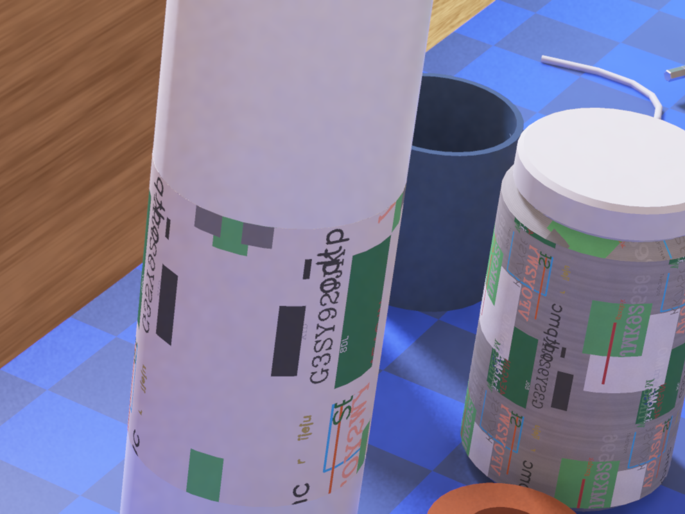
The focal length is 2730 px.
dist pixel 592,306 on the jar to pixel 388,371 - 15 centimeters
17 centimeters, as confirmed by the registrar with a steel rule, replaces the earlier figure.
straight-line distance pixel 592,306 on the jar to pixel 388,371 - 17 centimeters
